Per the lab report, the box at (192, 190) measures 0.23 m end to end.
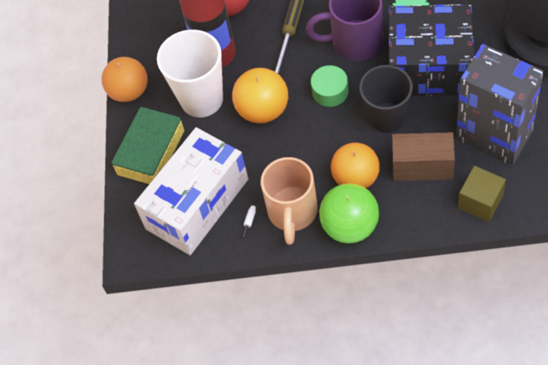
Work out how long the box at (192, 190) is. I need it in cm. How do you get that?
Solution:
True size = 23.0 cm (your figure)
So the length is 23.0 cm.
